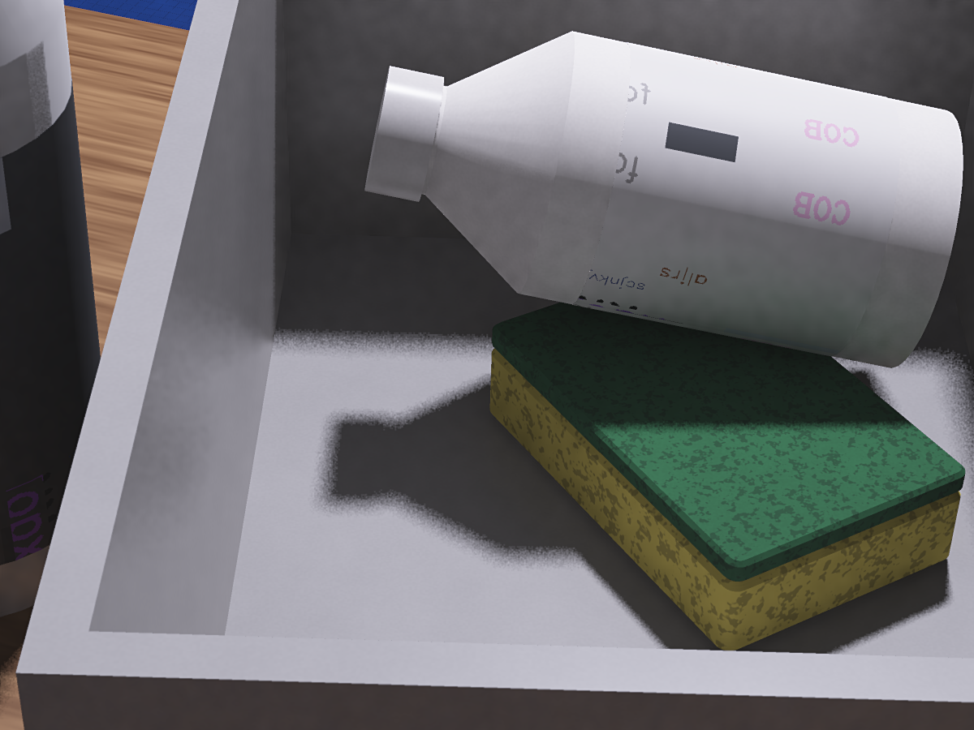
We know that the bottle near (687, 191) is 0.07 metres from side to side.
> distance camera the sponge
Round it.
0.55 metres
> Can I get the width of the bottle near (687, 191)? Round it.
0.07 metres
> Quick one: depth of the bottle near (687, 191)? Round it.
0.55 metres
